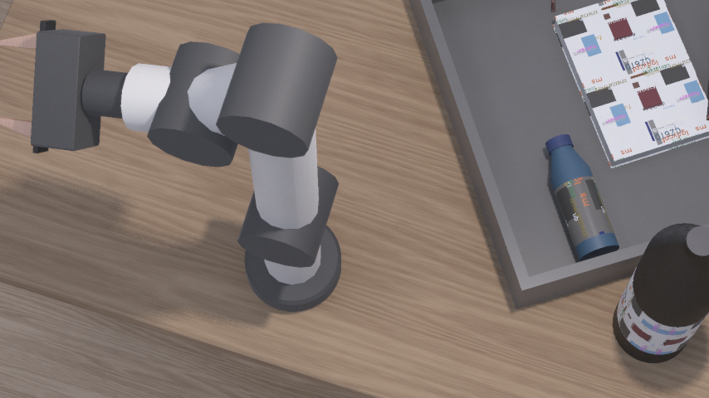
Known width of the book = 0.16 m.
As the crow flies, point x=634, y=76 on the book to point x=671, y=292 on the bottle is 0.46 m.
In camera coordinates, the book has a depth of 2.48 m.
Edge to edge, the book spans 0.16 m.
